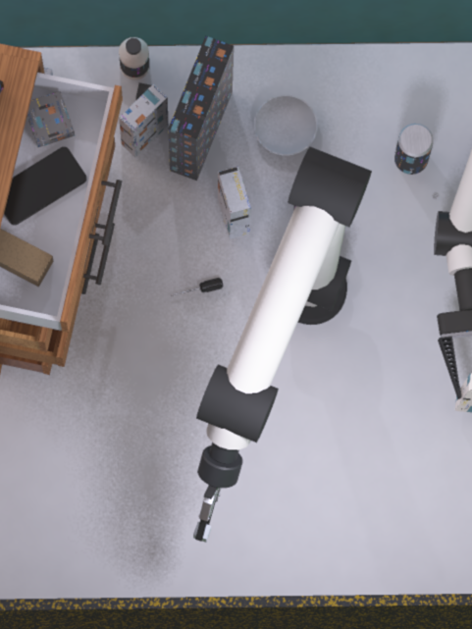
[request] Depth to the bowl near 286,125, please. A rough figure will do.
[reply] 17 feet
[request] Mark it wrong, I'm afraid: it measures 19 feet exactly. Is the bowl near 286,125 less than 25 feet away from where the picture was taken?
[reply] Yep
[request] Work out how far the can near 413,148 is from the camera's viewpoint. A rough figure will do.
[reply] 19 feet
